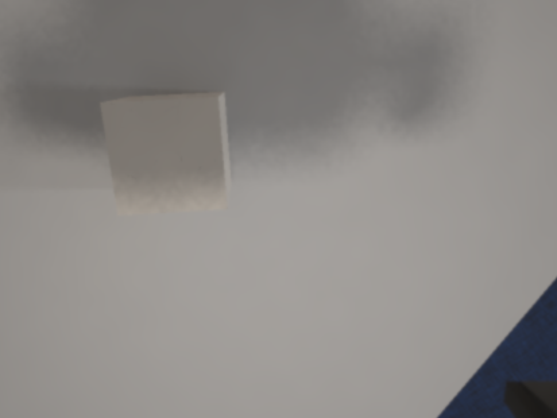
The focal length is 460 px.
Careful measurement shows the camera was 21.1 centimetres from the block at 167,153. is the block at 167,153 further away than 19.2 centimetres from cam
Yes.

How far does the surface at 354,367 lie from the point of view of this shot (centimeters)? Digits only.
31.2

